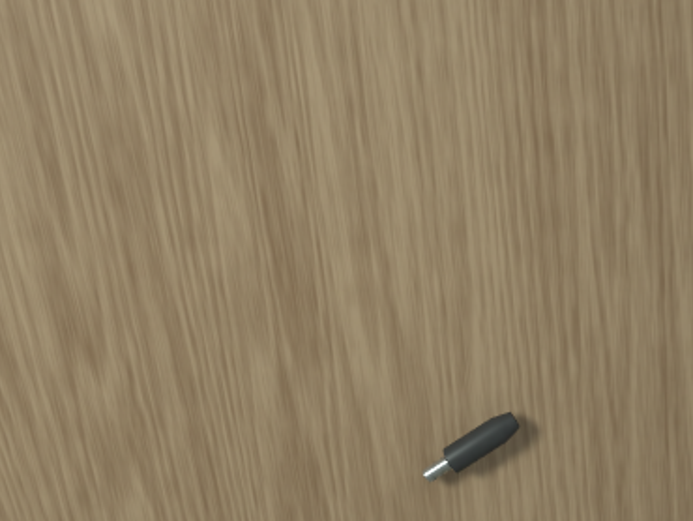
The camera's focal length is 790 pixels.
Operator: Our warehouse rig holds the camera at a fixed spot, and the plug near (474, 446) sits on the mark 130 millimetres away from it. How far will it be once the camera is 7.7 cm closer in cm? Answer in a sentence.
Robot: That comes to 5.3 cm.
